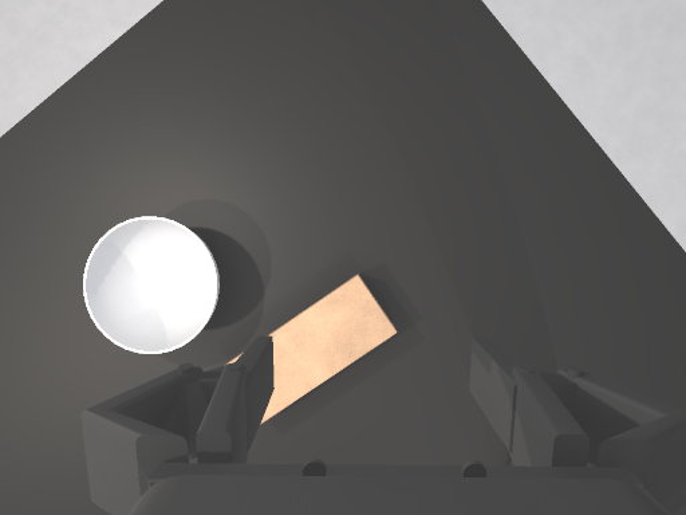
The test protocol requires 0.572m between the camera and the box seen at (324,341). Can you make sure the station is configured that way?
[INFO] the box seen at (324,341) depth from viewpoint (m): 0.445
